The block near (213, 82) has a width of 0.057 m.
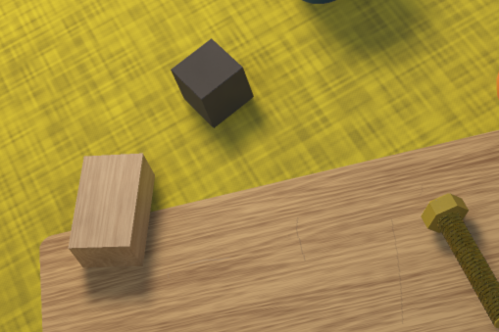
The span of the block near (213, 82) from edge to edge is 0.057 m.
